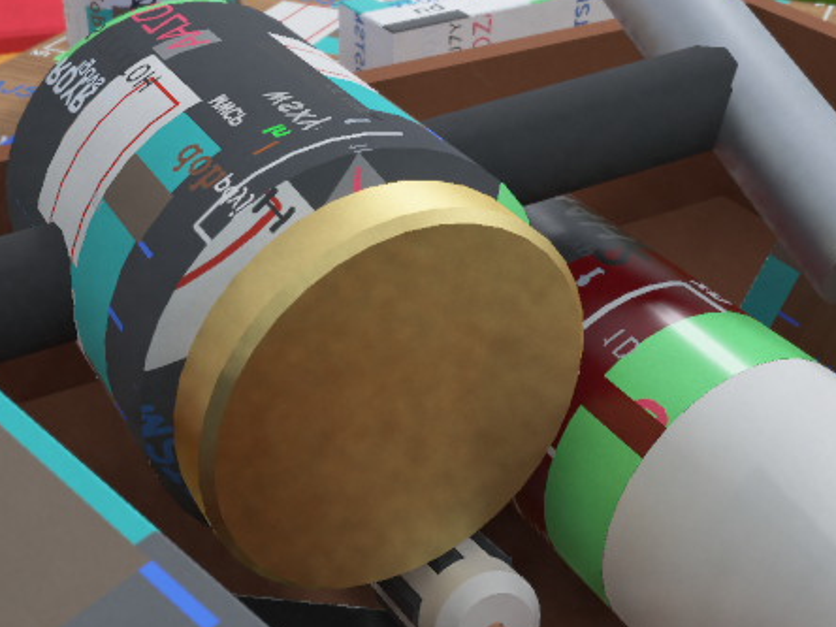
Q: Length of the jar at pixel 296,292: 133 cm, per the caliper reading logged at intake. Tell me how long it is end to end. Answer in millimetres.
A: About 133 millimetres, going by the photo. Is 133 cm a typo?
